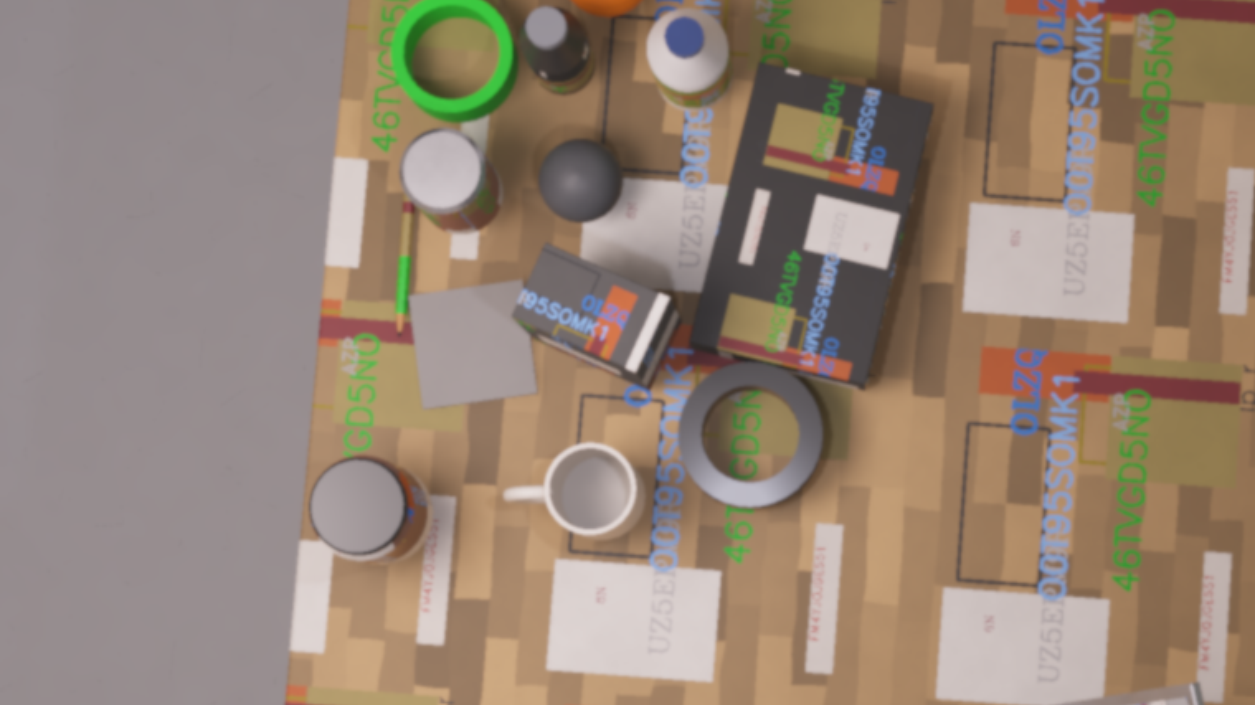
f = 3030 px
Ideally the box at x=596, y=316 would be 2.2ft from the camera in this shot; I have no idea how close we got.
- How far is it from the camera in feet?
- 7.4ft
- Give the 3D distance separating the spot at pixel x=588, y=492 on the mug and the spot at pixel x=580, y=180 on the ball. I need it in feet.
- 0.8ft
